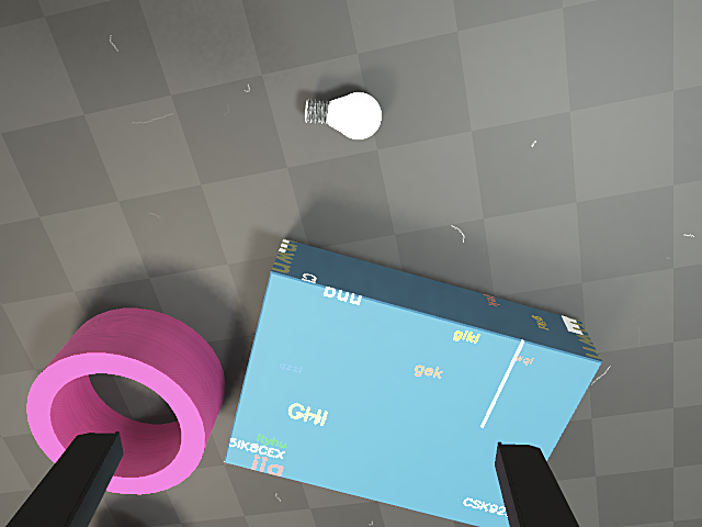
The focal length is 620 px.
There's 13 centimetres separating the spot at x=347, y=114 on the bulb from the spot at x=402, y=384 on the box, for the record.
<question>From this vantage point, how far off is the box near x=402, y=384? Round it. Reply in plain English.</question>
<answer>The camera is separated from the box near x=402, y=384 by 30 centimetres.</answer>
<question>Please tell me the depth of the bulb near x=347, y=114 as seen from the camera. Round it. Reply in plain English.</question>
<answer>The depth of the bulb near x=347, y=114 is 27 centimetres.</answer>
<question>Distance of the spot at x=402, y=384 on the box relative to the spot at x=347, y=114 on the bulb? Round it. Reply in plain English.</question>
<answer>The direct distance between the spot at x=347, y=114 on the bulb and the spot at x=402, y=384 on the box works out to 13 centimetres.</answer>
